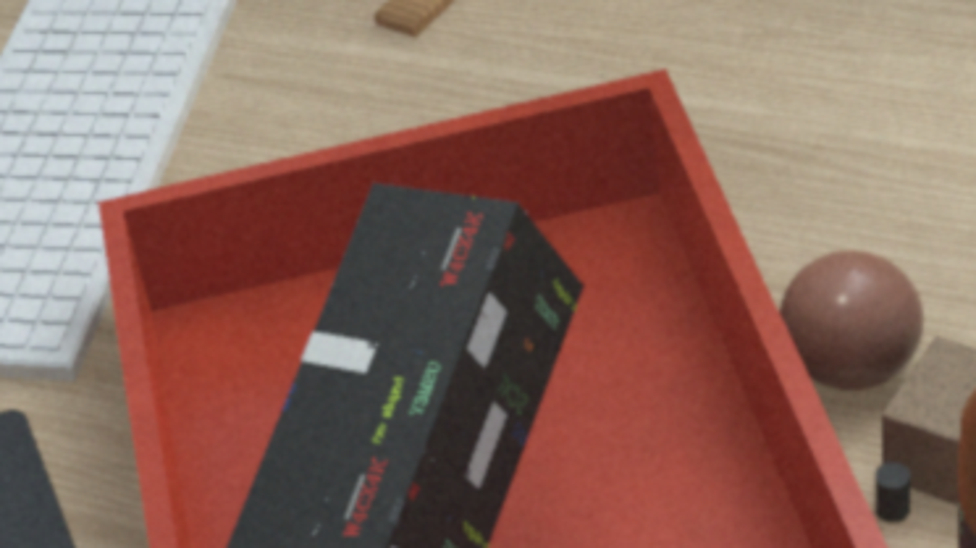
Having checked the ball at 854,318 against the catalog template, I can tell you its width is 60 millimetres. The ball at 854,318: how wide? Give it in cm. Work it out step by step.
True size = 6.0 cm (given)
There's nothing to calculate: the width is 6.0 cm.
